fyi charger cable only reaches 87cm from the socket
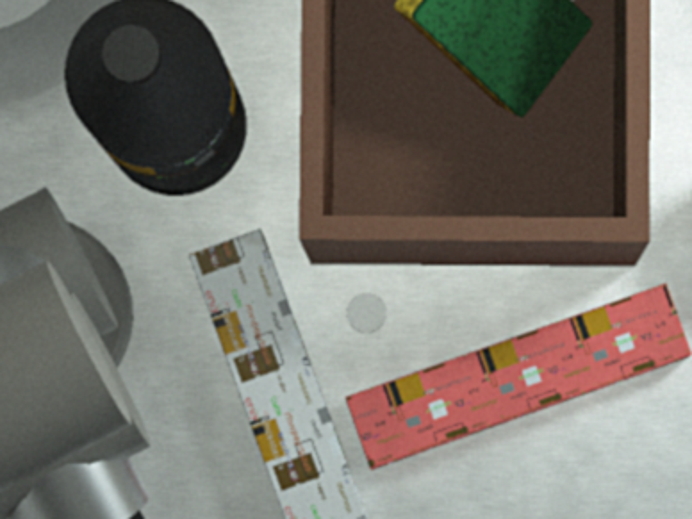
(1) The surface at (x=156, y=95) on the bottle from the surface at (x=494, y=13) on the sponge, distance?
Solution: 26cm
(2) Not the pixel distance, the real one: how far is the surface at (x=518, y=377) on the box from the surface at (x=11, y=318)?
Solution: 51cm
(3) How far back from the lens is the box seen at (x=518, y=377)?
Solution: 214cm
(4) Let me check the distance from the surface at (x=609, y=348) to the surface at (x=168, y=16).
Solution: 37cm
